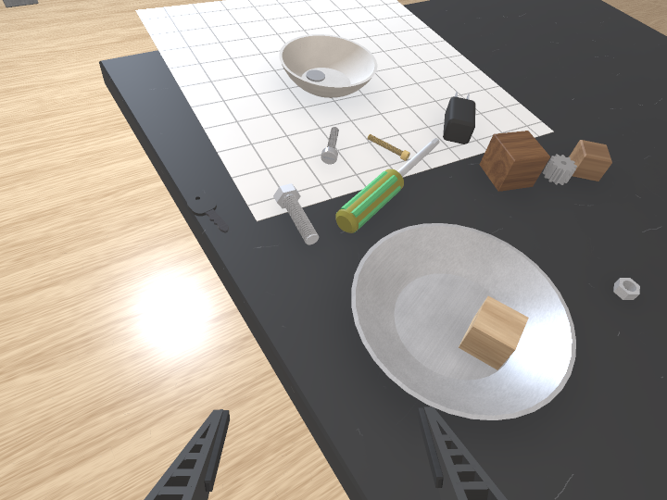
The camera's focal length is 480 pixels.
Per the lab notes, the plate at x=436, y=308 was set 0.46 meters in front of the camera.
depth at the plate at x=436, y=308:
0.46 meters
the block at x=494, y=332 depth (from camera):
0.405 meters
